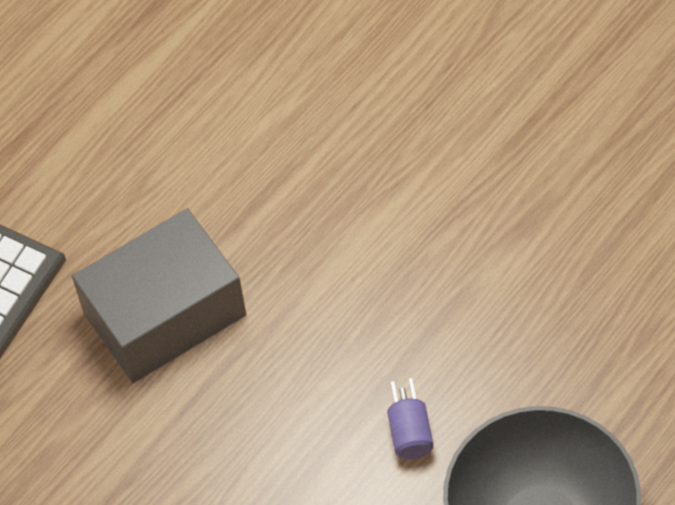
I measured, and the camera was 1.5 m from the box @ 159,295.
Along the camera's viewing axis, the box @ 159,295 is 1.5 m out.
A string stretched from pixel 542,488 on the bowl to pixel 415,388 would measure 0.1 m.
